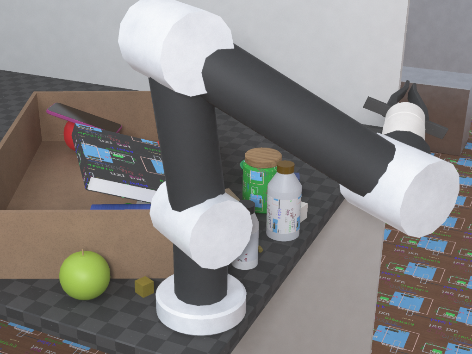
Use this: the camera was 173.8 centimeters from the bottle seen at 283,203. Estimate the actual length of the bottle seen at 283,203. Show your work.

Distance: about 173.8 cm (your figure)
Edges: (282, 241), (285, 161)
Size in pixels = sqrt((285 - 282)^2 + (241 - 161)^2) = 80 px
Focal length: about 760 px
Real size = distance * size in pixels / focal length = 173.8 * 80 / 760 = 18.3 cm
